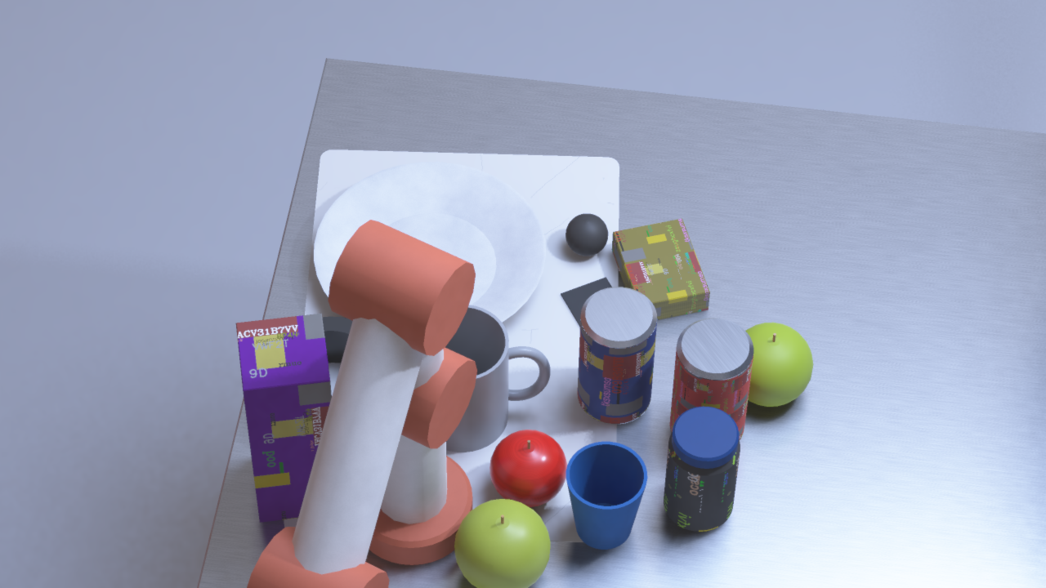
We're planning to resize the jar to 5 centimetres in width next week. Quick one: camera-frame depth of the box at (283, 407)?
Roughly 219 centimetres
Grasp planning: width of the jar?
Roughly 6 centimetres
